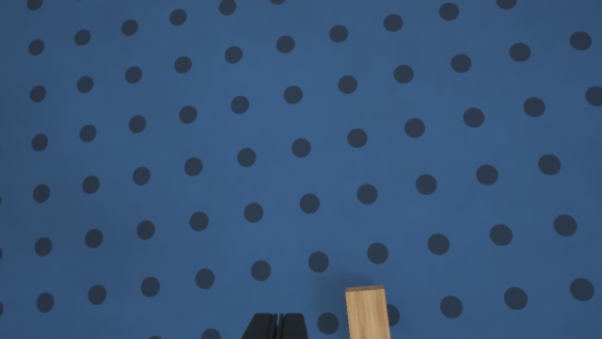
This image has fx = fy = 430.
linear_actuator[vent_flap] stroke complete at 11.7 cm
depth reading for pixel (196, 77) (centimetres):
28
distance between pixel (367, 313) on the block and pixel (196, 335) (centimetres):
10.3
